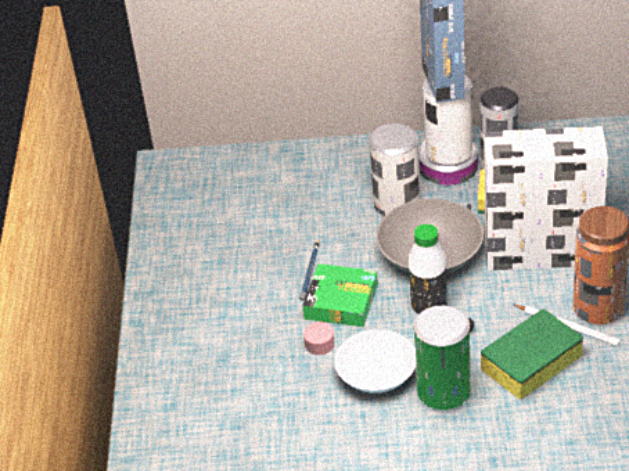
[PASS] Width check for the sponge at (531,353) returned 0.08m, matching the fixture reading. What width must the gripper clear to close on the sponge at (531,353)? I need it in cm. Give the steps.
Physical size ≈ 8.0 cm (given)
There's nothing to calculate: the width is 8.0 cm.
